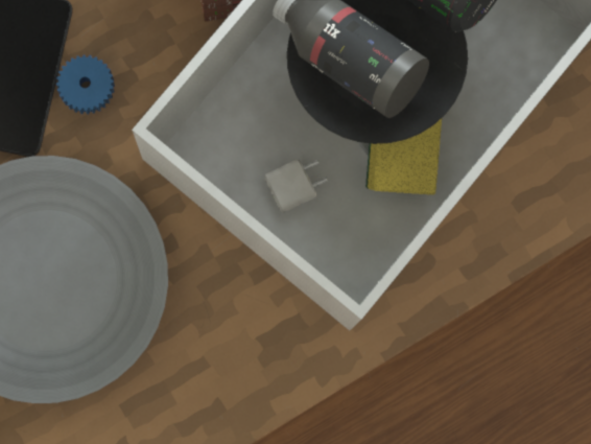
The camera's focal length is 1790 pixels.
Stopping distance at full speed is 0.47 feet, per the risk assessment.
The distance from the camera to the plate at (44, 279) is 5.6 feet.
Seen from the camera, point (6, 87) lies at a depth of 5.7 feet.
